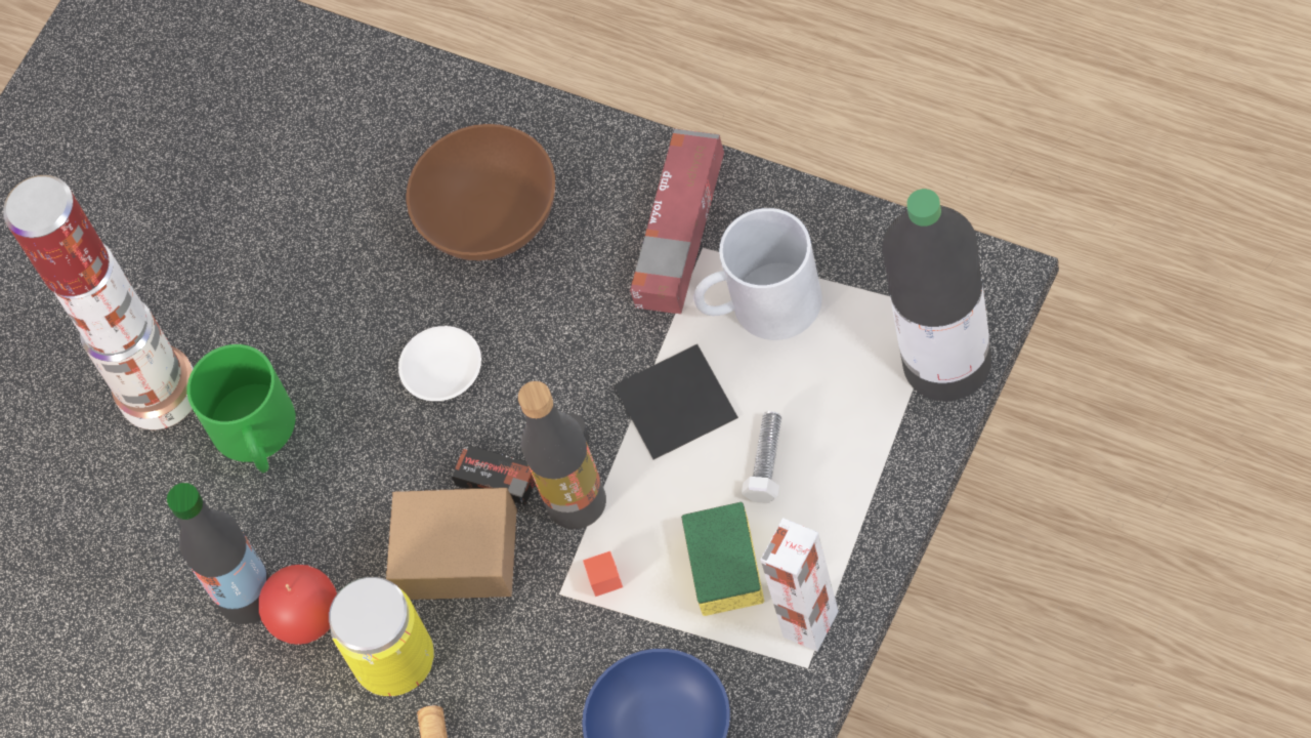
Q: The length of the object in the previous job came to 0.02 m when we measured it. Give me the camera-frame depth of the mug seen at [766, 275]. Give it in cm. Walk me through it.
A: Physical size ≈ 10.8 cm
Edge pixels: (720, 252), (820, 295)
Size in pixels = √((820 − 720)² + (295 − 252)²) = 109 px
Focal length ≈ 3220 px
Distance = focal length × physical size ÷ size in pixels = 3220 × 10.8 ÷ 109 = 319.0 cm
